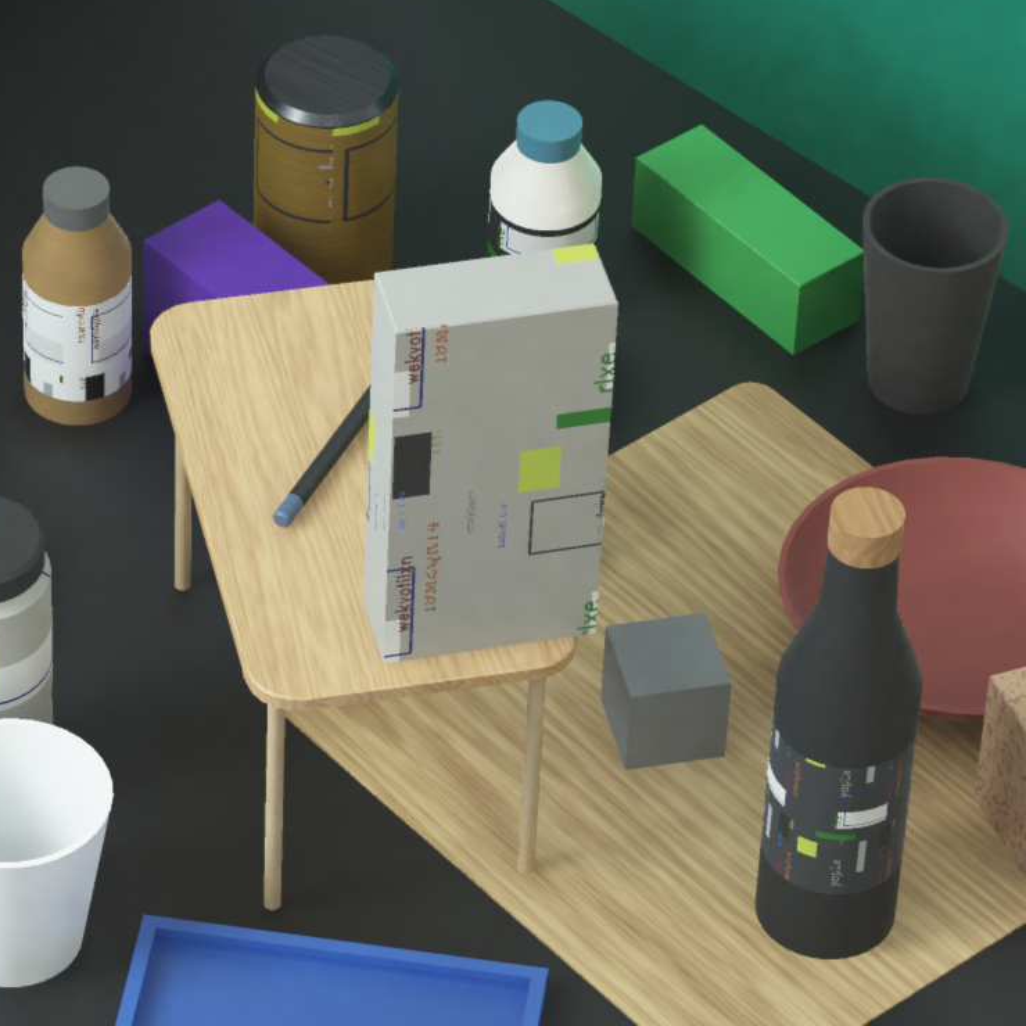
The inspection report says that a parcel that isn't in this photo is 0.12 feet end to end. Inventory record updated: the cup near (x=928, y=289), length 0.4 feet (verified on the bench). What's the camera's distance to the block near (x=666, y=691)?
9.9 feet
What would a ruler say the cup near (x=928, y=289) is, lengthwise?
0.4 feet
